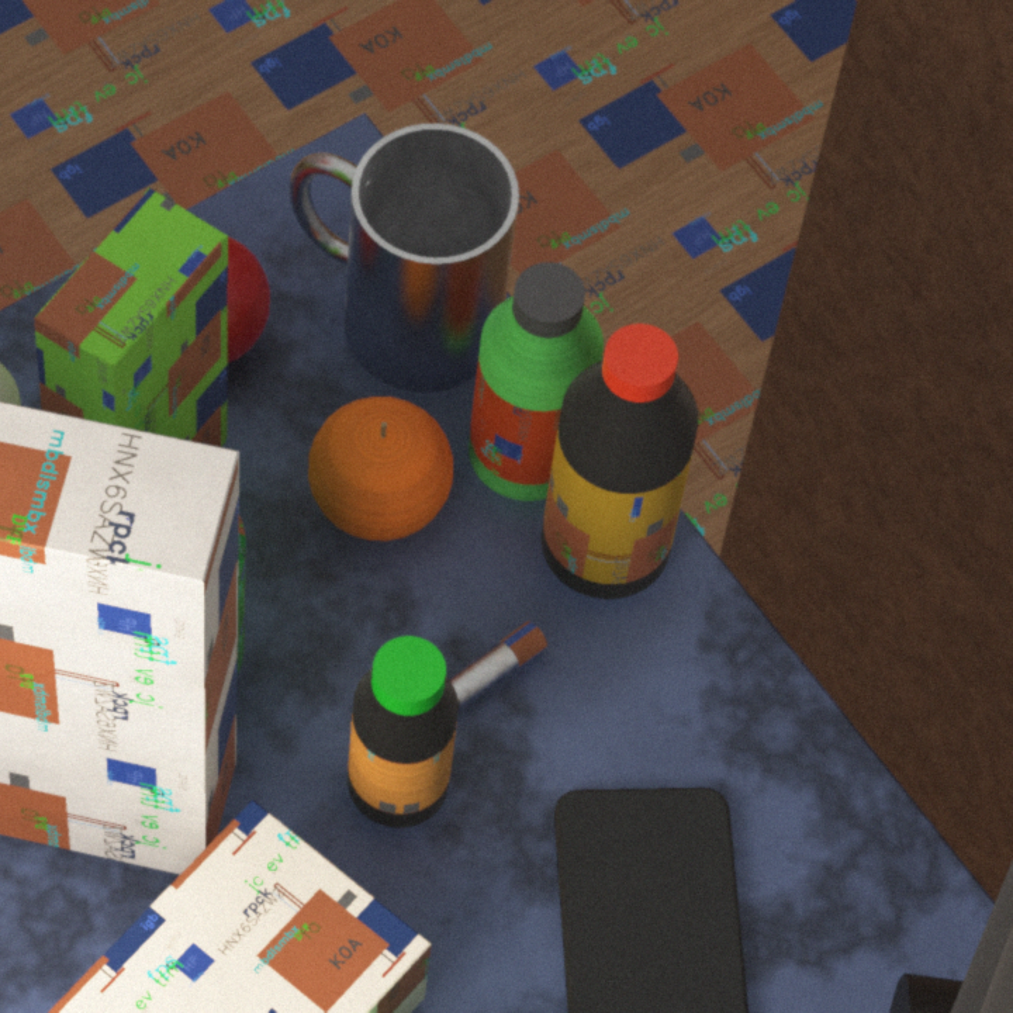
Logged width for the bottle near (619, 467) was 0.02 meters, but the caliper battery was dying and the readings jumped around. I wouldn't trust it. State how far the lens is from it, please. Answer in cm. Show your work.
True size: about 5.7 cm
Edge pixels: (554, 447), (687, 474)
Size in the image = sqrt((687 - 554)^2 + (474 - 447)^2) = 136 px
Focal length: about 3830 px
Depth = focal length * true size / size in the image = 3830 * 5.7 / 136 = 160.5 cm
